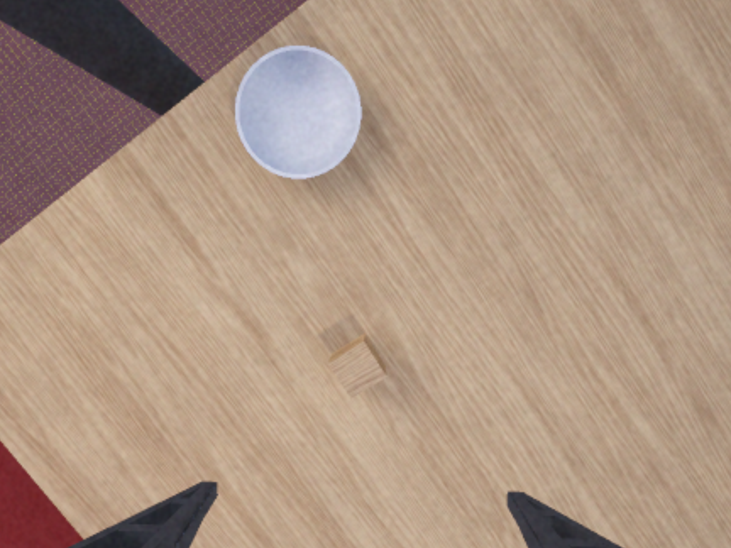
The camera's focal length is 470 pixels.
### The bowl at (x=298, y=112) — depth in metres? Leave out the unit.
0.385

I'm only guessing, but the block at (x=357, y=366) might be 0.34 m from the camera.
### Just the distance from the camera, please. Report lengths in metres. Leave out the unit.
0.366

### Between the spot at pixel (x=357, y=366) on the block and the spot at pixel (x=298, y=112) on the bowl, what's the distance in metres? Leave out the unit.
0.205

